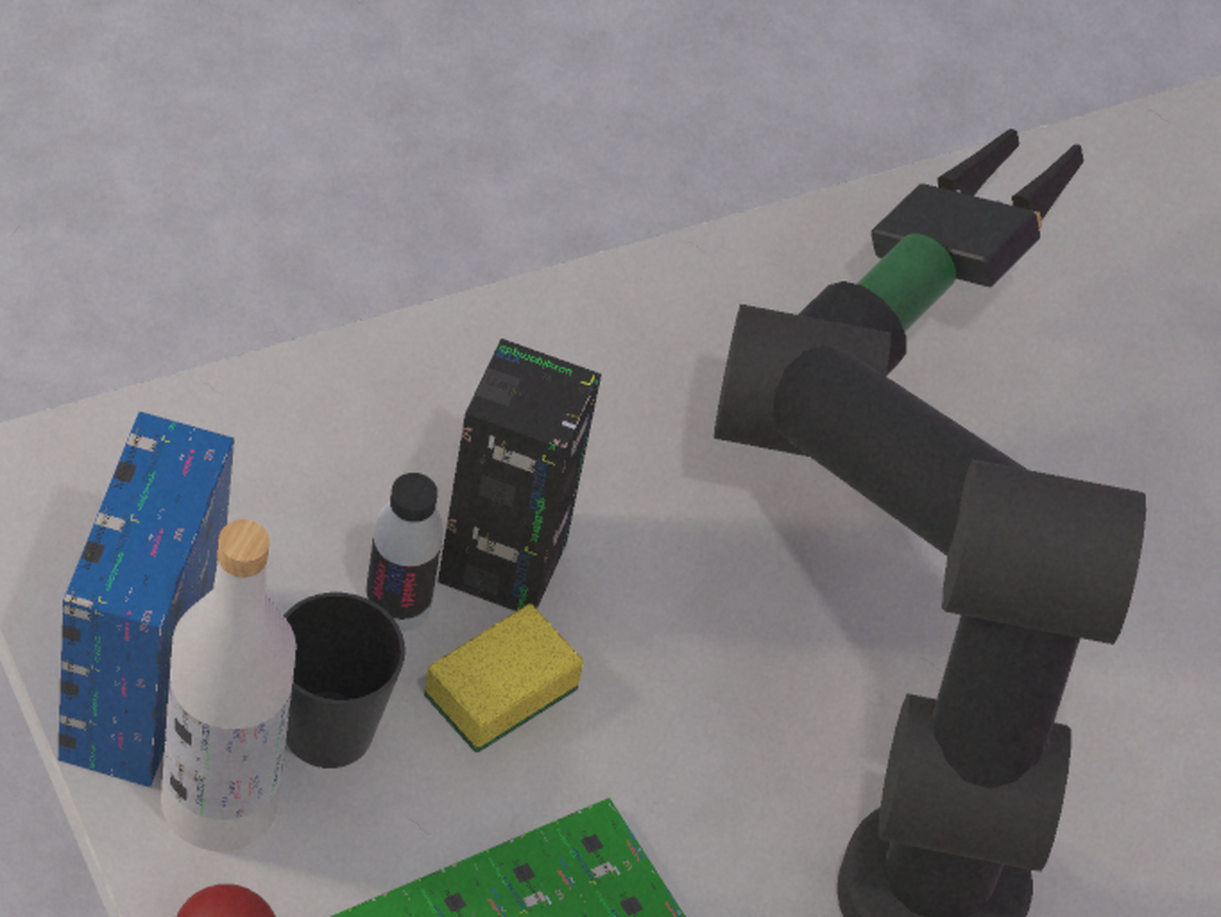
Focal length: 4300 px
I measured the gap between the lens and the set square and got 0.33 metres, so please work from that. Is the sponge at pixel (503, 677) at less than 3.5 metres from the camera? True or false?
true
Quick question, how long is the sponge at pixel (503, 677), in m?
roughly 0.1 metres
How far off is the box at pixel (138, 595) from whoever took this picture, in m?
roughly 2.65 metres
